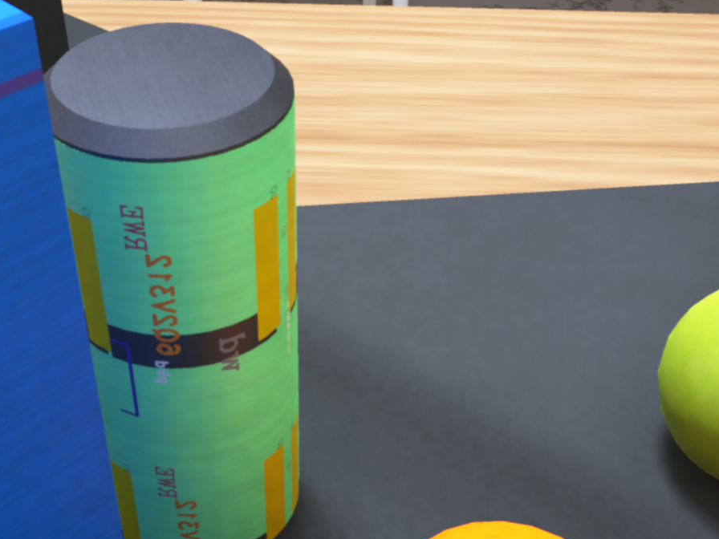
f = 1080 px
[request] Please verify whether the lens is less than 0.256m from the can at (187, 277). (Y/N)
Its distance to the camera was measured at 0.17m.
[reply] Y
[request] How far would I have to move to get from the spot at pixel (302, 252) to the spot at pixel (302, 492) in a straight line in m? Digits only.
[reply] 0.087
